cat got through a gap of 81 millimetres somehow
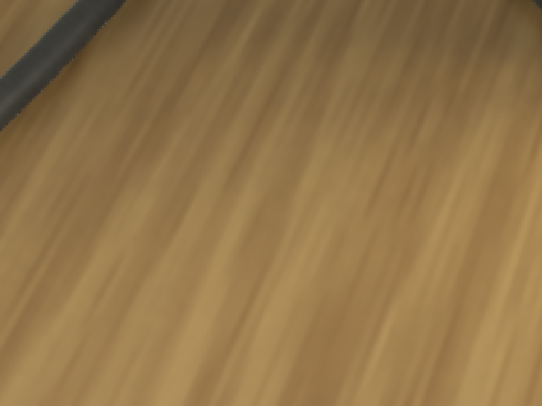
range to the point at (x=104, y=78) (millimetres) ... 436
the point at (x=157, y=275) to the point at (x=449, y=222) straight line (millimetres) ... 48
